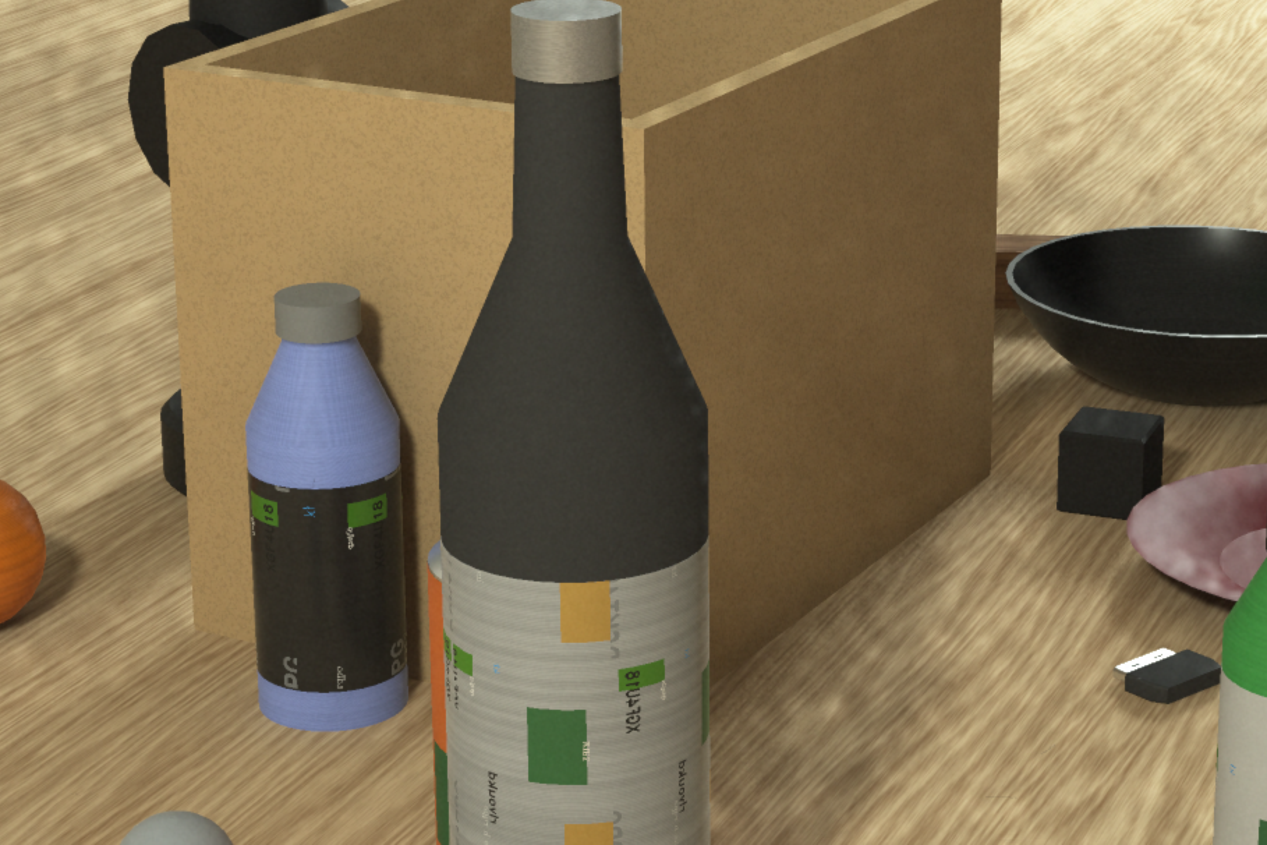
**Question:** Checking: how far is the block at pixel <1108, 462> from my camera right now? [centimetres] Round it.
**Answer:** 133 centimeters

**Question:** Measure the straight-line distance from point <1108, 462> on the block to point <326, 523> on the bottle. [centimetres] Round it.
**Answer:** 37 centimeters

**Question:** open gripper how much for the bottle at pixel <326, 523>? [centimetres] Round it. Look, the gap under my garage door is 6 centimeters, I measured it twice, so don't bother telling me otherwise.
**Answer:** 5 centimeters

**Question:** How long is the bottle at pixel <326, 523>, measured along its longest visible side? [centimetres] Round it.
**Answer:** 16 centimeters

